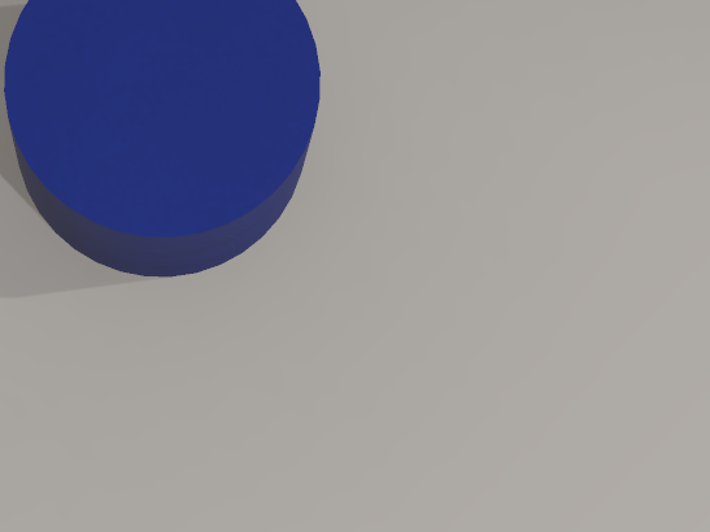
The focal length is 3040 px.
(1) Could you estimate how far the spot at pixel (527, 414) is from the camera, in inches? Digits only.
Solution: 13.4
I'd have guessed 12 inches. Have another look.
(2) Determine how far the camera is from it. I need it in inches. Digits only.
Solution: 13.4
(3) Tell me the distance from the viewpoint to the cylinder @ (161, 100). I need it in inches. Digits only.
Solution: 12.4
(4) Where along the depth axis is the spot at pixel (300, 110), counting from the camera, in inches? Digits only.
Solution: 12.4
